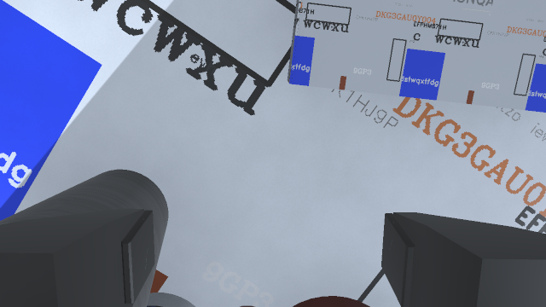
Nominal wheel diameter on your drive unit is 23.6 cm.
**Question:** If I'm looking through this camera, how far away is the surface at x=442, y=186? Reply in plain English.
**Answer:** I'd estimate 27.5 cm.

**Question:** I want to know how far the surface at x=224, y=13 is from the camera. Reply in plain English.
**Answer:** Around 25.2 cm.

